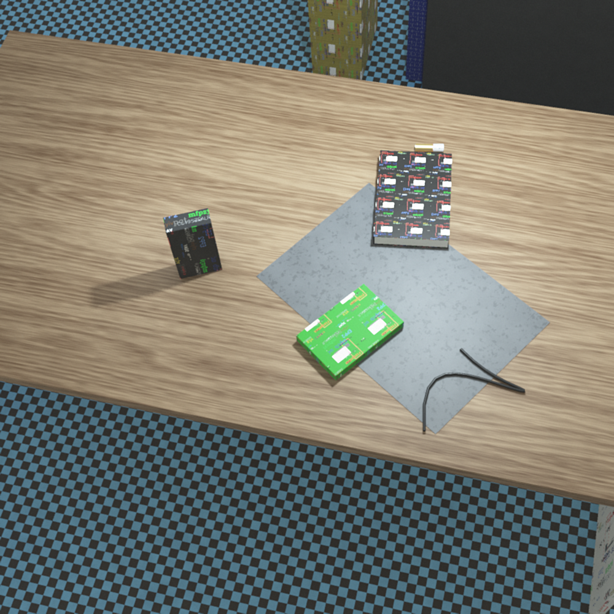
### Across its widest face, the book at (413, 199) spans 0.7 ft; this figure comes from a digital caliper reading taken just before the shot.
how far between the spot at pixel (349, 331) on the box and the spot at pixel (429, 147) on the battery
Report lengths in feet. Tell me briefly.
Straight line: 2.2 ft.

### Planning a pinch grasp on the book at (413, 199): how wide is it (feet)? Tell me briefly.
Based on your figure, 0.7 ft.

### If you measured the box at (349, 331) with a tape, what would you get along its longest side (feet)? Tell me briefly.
0.8 ft end to end.

